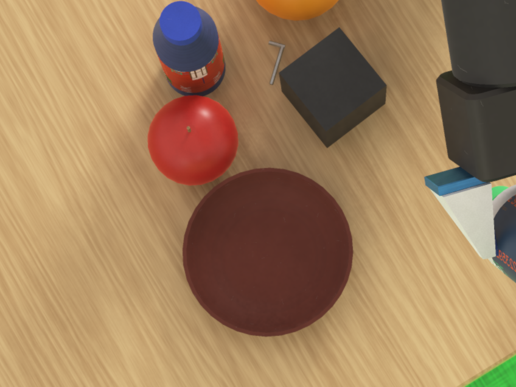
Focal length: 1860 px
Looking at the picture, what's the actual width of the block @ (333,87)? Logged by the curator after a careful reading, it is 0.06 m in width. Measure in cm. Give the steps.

True span = 6.0 cm, as given
There's nothing to calculate: the width is 6.0 cm.
